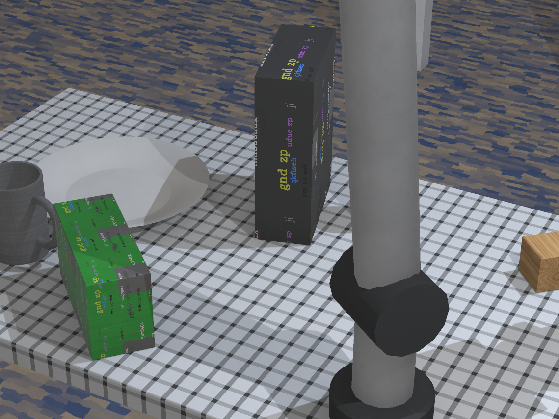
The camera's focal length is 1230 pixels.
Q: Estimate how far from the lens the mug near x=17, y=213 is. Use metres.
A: 1.37 m.
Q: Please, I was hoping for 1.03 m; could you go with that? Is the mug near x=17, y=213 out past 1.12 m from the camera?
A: Yes.
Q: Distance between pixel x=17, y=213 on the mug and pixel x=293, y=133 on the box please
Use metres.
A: 0.32 m.
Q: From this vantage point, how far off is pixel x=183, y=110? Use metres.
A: 3.27 m.
